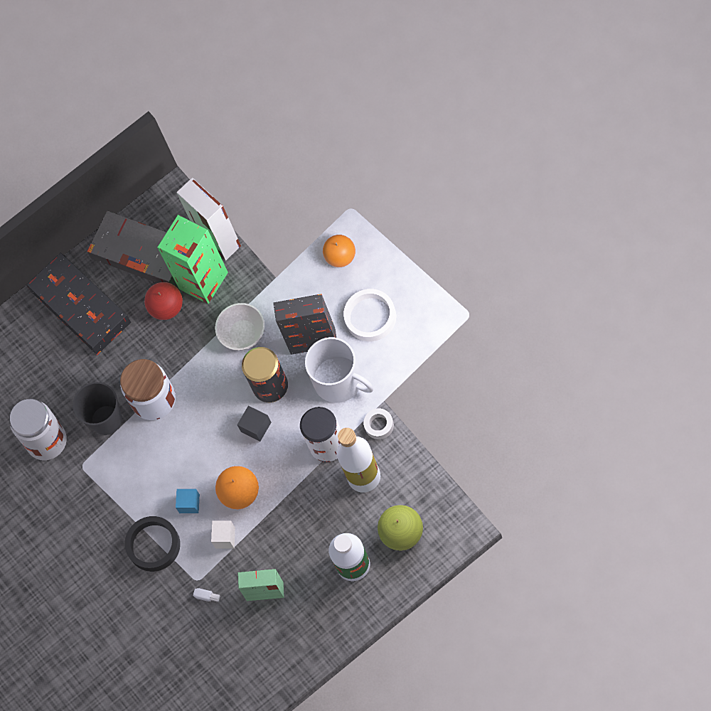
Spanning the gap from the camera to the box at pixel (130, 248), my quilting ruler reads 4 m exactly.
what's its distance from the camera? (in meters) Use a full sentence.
The z-distance from the camera to the box at pixel (130, 248) is 4 m.
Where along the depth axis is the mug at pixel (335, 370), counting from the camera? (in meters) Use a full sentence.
Along the camera's viewing axis, the mug at pixel (335, 370) is 3.9 m out.
